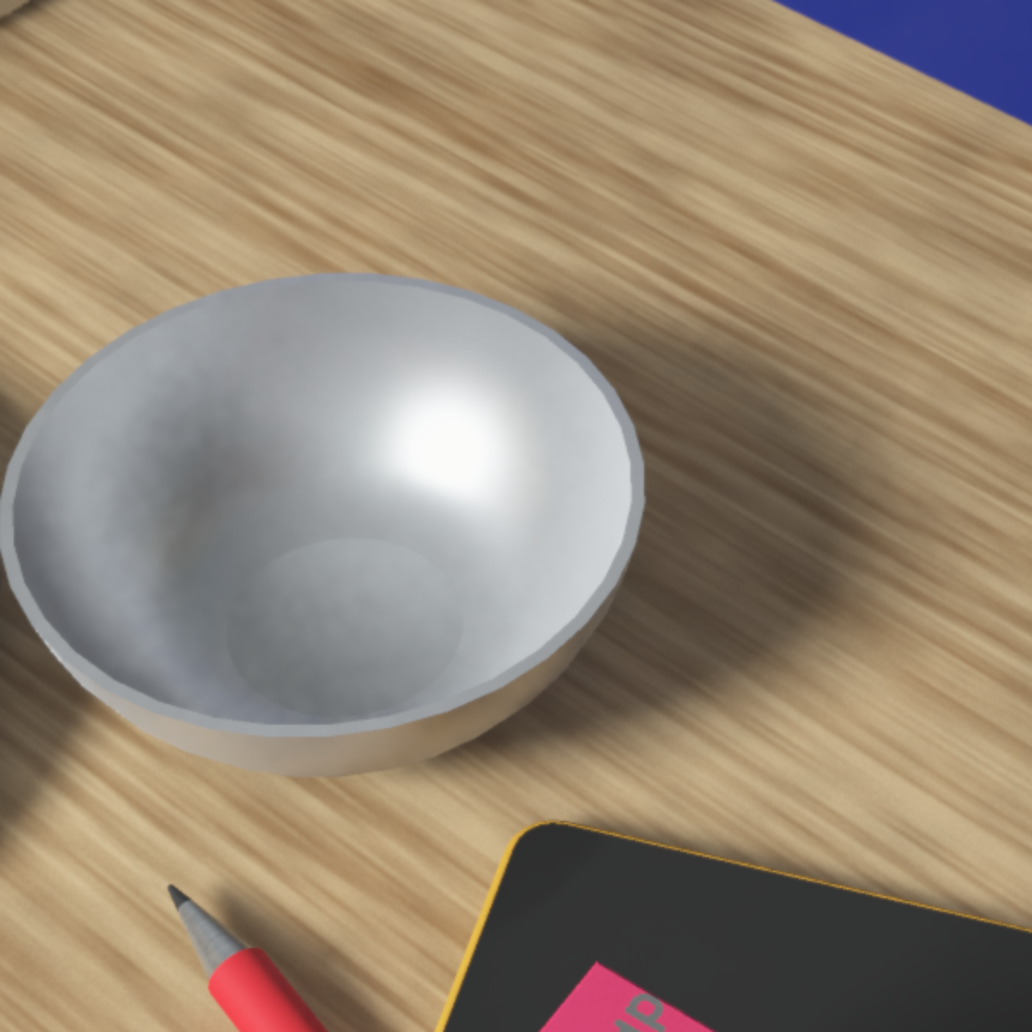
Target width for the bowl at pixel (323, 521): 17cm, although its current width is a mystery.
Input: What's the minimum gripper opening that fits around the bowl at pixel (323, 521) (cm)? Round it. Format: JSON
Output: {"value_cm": 14}
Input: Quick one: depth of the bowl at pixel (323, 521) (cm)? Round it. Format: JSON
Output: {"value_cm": 55}
